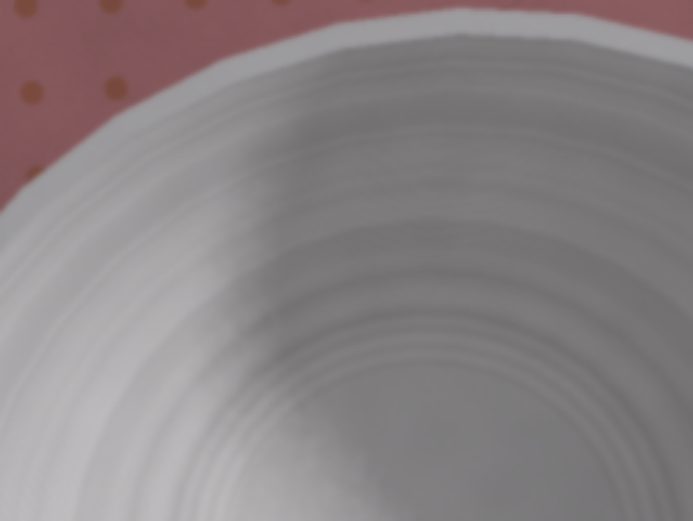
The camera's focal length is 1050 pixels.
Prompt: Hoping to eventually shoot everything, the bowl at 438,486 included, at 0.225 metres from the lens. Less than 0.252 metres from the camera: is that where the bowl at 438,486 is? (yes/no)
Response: yes

